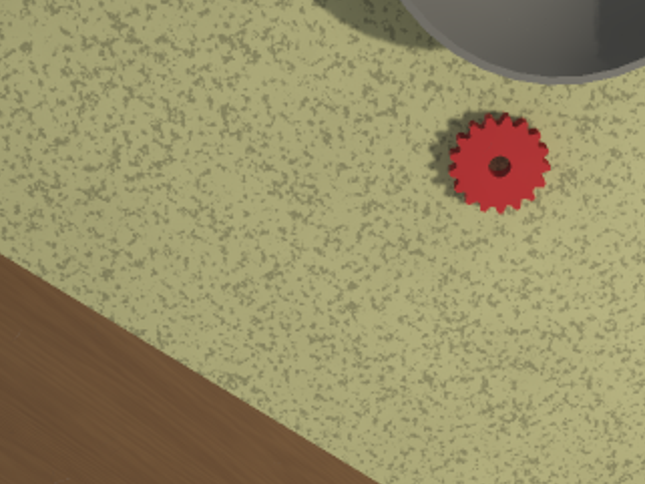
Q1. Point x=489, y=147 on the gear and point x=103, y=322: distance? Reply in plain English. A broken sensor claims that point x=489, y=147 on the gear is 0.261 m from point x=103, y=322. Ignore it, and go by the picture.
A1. I get 0.205 m.

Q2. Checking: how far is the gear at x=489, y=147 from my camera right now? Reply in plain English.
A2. Around 0.355 m.

